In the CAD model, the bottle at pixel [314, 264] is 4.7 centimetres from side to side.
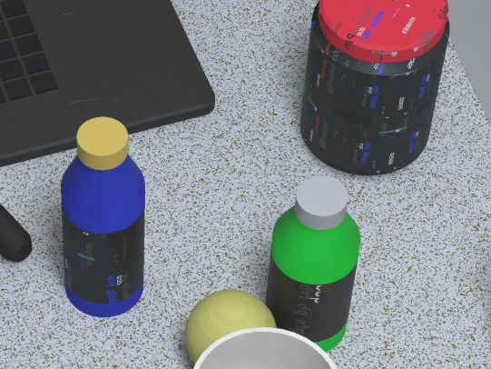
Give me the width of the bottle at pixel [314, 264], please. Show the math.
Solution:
Physical size ≈ 4.7 cm, as given
No estimate is needed, so the answer is 4.7 cm.
